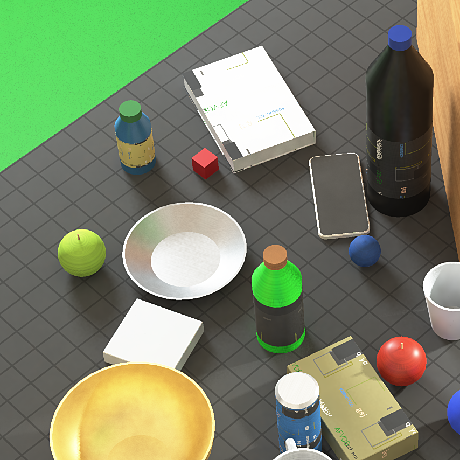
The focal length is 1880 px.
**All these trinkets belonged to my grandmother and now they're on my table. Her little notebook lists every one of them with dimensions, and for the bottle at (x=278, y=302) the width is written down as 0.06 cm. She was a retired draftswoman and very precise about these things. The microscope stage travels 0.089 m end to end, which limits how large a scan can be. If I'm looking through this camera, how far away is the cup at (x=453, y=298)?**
2.46 m.

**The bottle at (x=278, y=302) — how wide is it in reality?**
That 0.06 cm doesn't fit this picture. I'd estimate 0.06 m.

